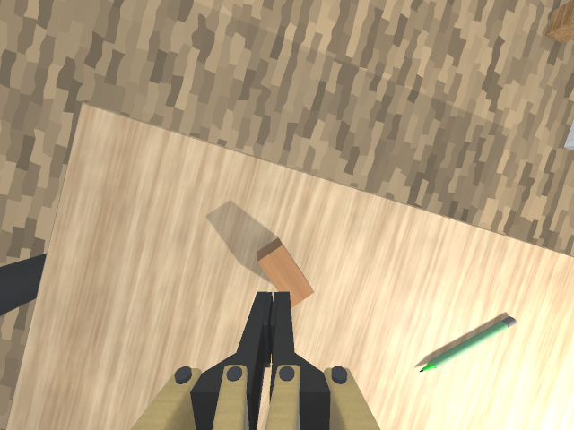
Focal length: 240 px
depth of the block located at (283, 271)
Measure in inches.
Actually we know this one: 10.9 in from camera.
10.9 in
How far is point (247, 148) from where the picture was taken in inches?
45.9 in
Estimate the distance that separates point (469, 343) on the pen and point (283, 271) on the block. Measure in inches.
12.9 in
